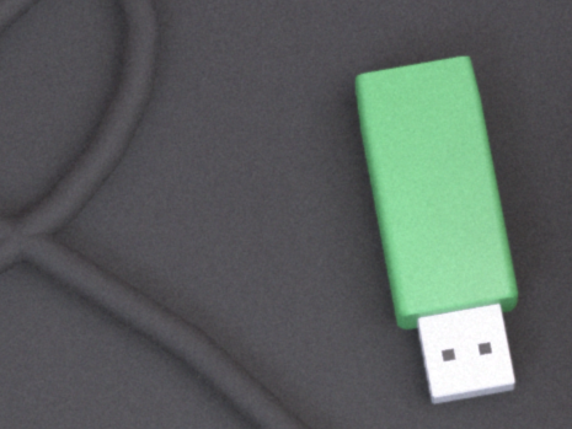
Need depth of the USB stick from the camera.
757 millimetres

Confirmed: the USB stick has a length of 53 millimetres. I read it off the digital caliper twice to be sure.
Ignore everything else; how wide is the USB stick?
19 millimetres

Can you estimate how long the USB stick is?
53 millimetres

